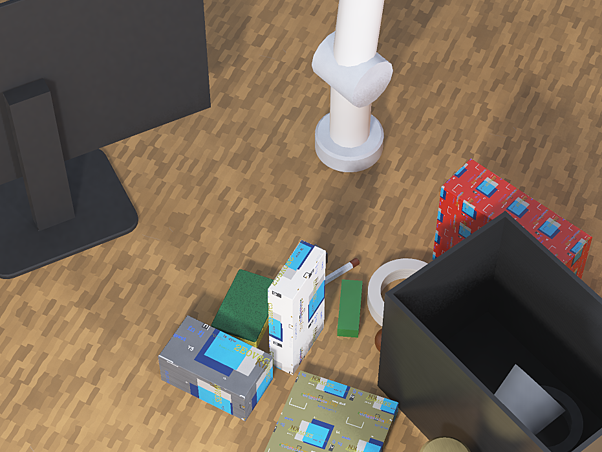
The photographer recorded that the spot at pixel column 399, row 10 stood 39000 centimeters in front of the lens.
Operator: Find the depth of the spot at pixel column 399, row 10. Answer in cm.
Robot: It looks closer to 239 centimeters, so I'd double-check that 39000 centimeters.
